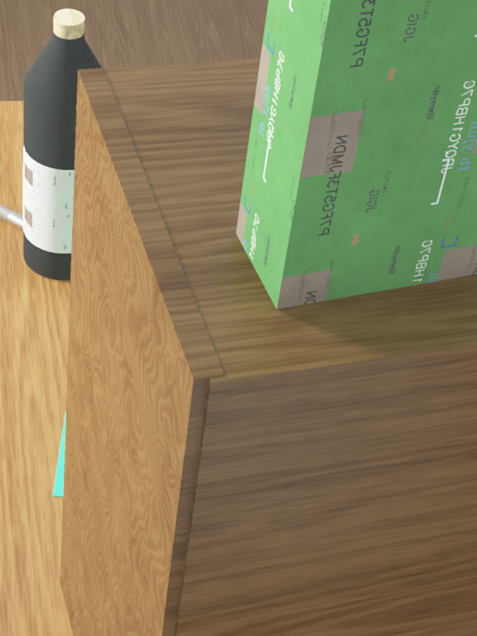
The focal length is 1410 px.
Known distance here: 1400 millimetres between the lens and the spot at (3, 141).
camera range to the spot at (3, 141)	1400 millimetres
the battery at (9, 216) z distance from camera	1304 millimetres
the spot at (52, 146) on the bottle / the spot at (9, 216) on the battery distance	162 millimetres
